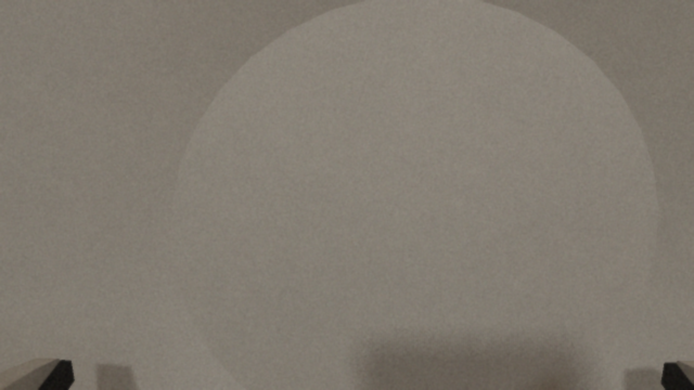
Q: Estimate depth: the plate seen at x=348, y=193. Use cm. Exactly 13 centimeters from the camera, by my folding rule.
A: 13
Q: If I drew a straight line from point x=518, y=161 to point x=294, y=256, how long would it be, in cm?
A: 4.8
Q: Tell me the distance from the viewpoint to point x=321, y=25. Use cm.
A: 12
